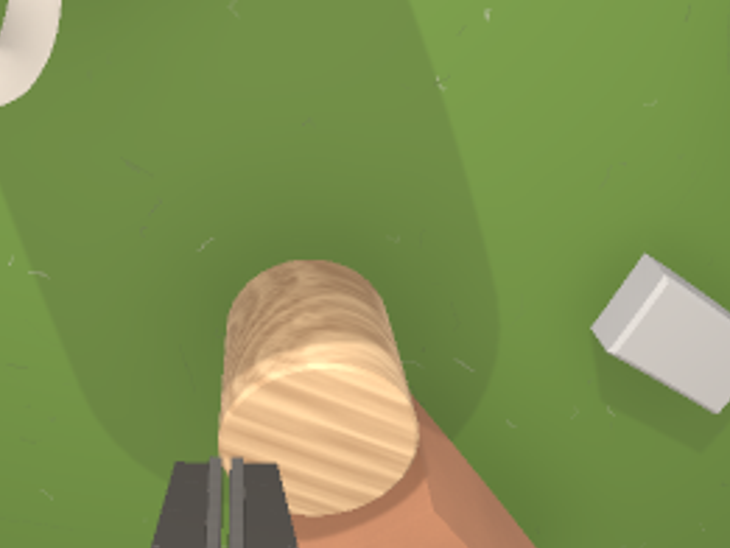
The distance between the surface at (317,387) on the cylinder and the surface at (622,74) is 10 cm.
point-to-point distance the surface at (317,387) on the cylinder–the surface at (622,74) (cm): 10
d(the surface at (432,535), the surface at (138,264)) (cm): 9.2
